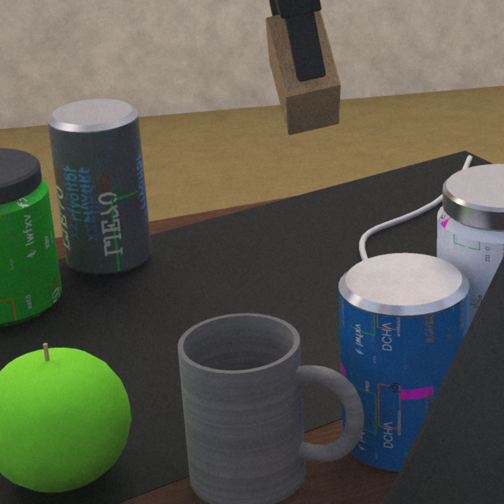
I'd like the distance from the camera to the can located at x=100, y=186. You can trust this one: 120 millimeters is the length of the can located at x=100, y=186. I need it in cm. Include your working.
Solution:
Actual size ≈ 12.0 cm (given)
Edge pixels: (91, 100), (108, 275)
Size in pixels = √((108 - 91)² + (275 - 100)²) = 176 px
Focal length ≈ 1290 px
Depth = focal length · actual size / size in pixels = 1290 · 12.0 / 176 = 88.0 cm
